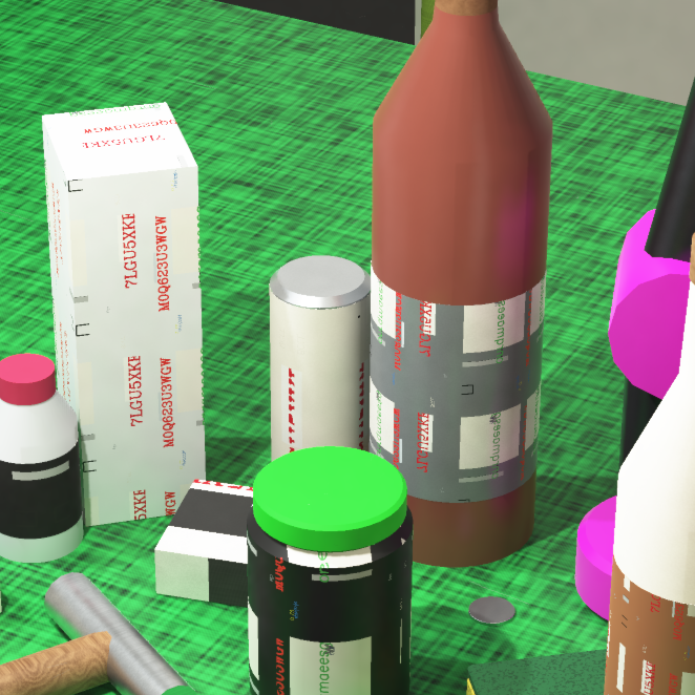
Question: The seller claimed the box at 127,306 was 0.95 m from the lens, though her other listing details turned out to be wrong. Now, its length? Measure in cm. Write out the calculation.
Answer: Depth ≈ 145.3 cm
Opposite edges: (117, 107), (141, 519)
Apparent span = sqrt((141 - 117)^2 + (519 - 107)^2) = 413 px
Focal length ≈ 2790 px
Physical span = depth * apparent span / focal length = 145.3 * 413 / 2790 = 21.5 cm
